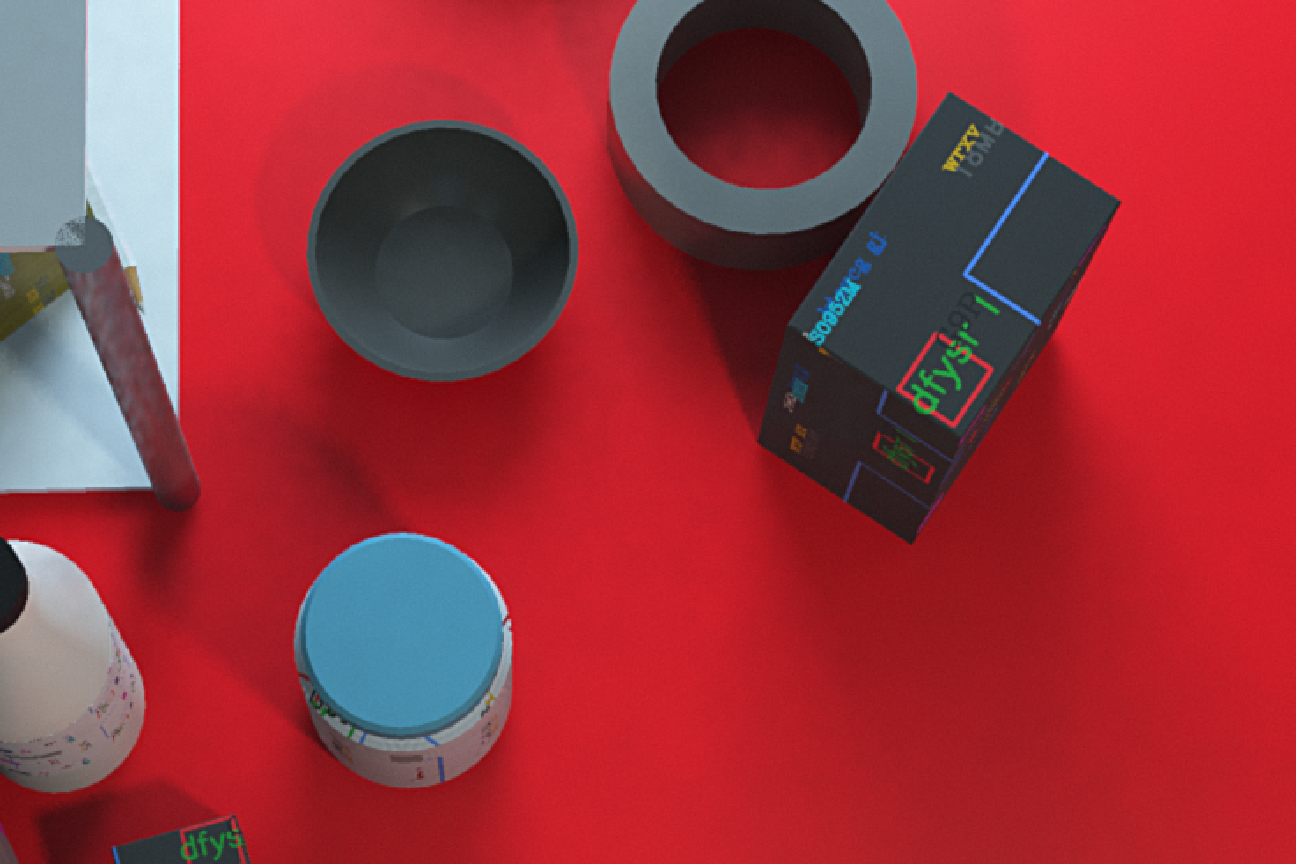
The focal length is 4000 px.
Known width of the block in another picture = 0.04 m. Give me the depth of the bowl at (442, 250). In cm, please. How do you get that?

Real size ≈ 9.4 cm
Opposite edges: (307, 250), (576, 250)
Size in pixels = 576 − 307 = 269 px
Distance from the camera = focal length × real size / size in pixels = 4000 × 9.4 / 269 = 139.8 cm
